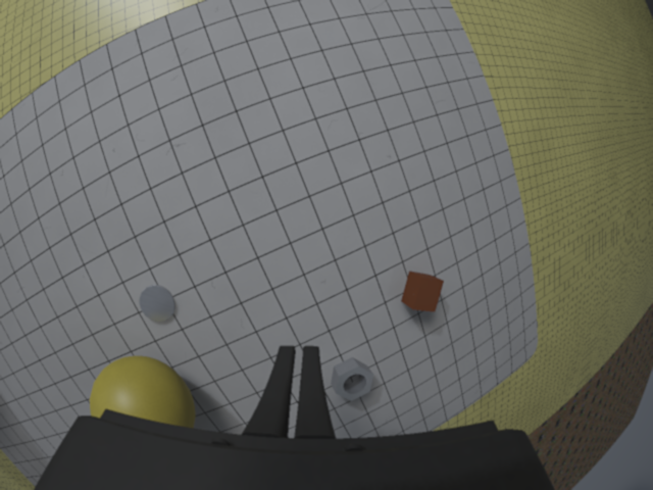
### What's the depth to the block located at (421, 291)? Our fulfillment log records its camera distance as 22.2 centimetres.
The answer is 22.2 centimetres.

